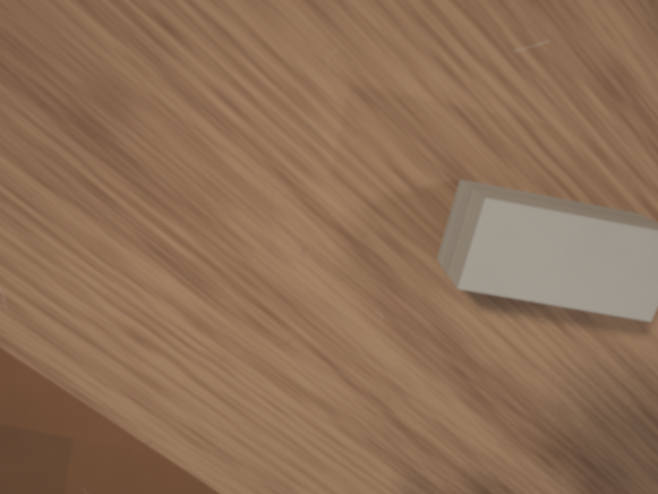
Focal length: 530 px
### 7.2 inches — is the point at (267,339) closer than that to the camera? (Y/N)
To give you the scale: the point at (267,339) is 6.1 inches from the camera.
Y

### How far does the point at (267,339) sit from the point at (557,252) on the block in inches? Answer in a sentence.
A straight line from the point at (557,252) on the block to the point at (267,339) would be 3.2 inches long.

